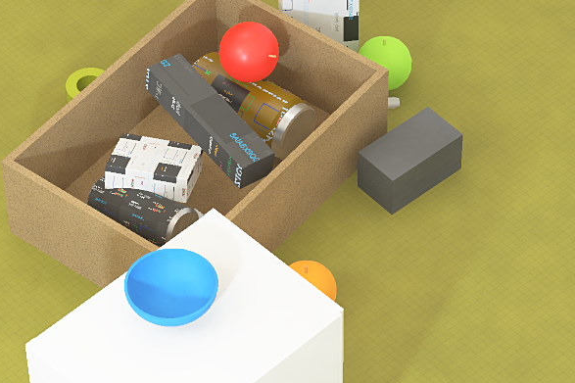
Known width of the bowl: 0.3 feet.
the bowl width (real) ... 0.3 feet
